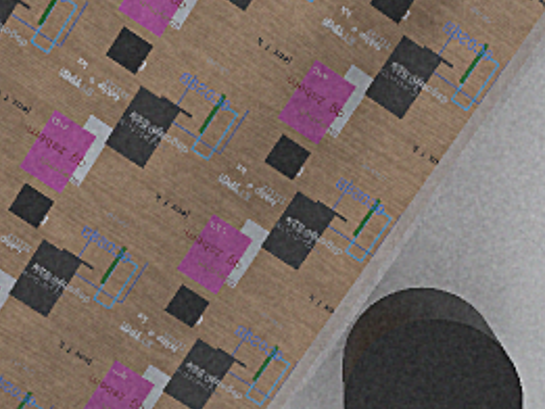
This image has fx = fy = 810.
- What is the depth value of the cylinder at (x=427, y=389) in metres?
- About 0.223 m.
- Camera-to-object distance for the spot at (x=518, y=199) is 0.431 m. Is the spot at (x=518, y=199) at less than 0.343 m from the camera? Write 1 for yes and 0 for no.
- 0
